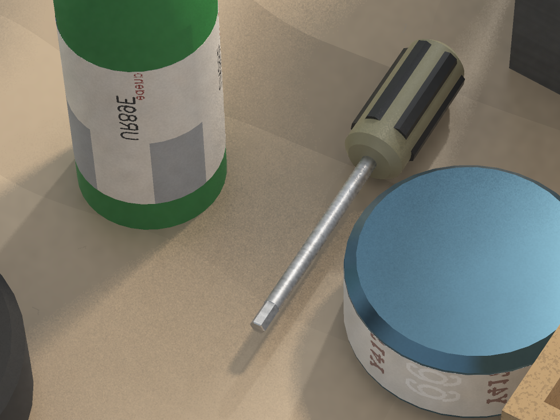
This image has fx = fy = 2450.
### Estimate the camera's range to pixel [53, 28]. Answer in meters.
About 0.918 m.

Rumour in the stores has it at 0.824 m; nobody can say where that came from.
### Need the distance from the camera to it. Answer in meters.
About 0.918 m.

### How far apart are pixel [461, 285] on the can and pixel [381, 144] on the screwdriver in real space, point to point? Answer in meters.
About 0.075 m.

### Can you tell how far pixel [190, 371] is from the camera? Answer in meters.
About 0.824 m.

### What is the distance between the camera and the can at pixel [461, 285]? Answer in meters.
About 0.801 m.

